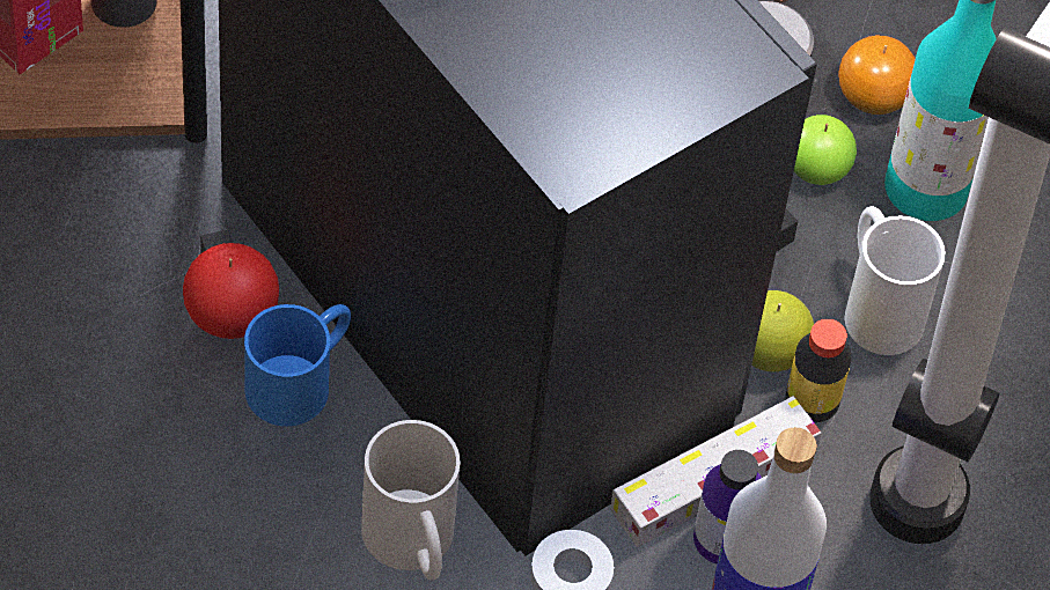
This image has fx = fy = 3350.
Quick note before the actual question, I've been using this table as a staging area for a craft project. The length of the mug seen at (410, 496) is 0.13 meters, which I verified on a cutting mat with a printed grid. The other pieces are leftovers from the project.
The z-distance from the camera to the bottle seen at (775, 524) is 2.61 meters.
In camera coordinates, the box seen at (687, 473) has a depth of 2.85 meters.
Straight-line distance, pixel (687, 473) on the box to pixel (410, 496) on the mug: 0.24 meters.
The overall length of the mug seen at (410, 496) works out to 0.13 meters.
